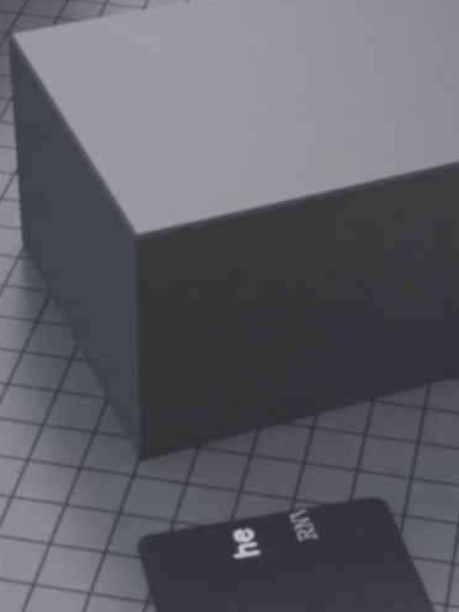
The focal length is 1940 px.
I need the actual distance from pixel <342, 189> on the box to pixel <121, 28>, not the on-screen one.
0.081 metres or so.
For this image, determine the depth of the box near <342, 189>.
About 0.4 metres from the camera.
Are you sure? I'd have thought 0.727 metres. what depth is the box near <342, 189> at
Roughly 0.4 metres from the viewpoint.
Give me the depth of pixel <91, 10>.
Around 0.581 metres.
